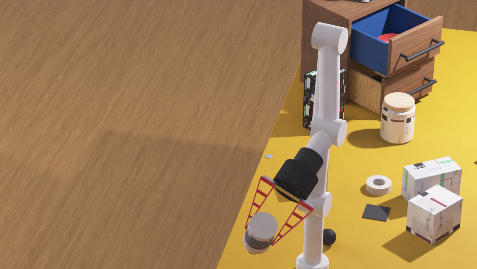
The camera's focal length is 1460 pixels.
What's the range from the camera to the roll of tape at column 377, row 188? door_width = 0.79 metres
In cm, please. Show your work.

Real span ≈ 6.2 cm
Edge pixels: (366, 185), (391, 185)
Apparent span = 391 − 366 = 25 px
Depth = focal length × real span / apparent span = 1460 × 6.2 / 25 = 362.1 cm
